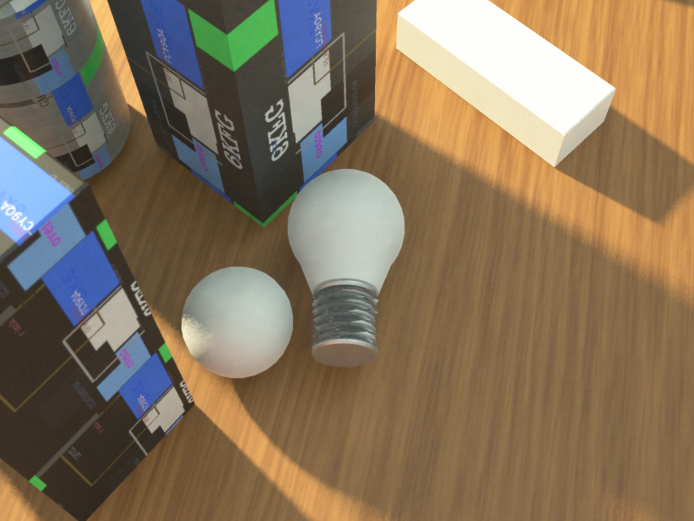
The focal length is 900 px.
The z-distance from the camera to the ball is 13 inches.
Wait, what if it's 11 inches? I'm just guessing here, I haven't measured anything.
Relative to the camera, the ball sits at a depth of 13 inches.
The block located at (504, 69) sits 16 inches from the camera.
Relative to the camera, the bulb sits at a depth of 13 inches.
